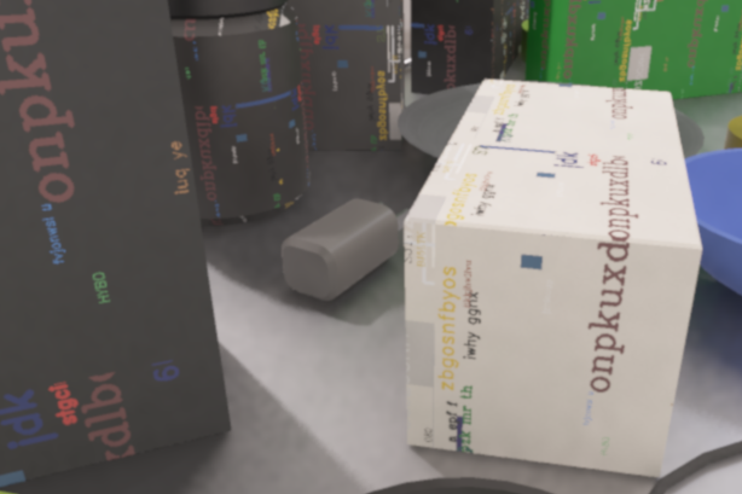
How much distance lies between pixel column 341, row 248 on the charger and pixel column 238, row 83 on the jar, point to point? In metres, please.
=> 0.085
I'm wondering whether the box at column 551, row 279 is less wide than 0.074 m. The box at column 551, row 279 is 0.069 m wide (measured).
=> yes
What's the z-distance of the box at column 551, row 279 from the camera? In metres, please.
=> 0.191
